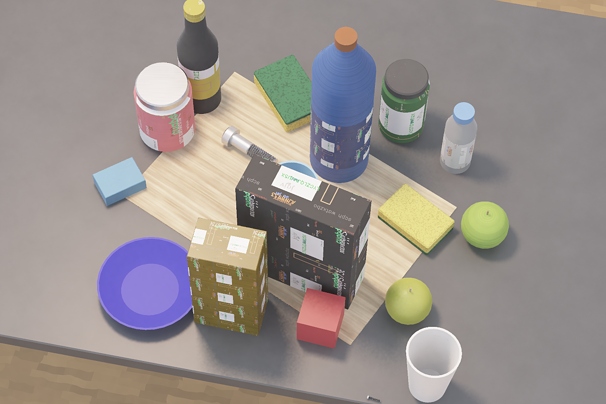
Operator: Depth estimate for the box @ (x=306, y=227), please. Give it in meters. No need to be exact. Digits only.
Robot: 2.1
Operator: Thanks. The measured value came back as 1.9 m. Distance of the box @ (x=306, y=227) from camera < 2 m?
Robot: Yes.
